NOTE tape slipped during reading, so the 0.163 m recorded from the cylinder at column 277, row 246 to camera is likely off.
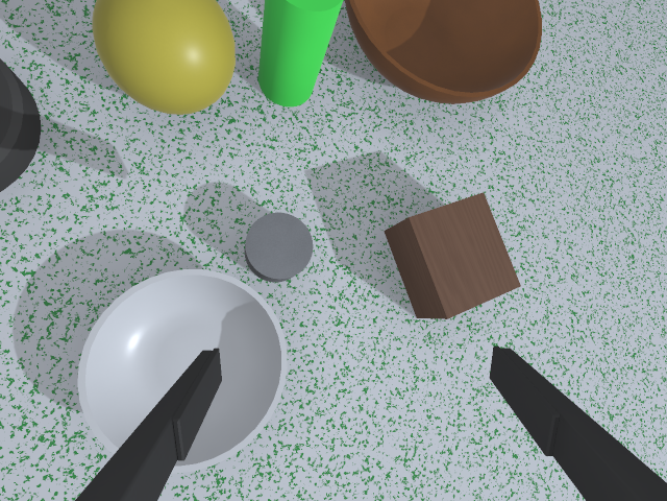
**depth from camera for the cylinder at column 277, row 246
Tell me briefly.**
Estimated at 0.196 m.

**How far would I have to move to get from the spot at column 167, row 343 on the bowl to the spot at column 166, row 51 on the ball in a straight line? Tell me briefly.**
Approximately 0.142 m.

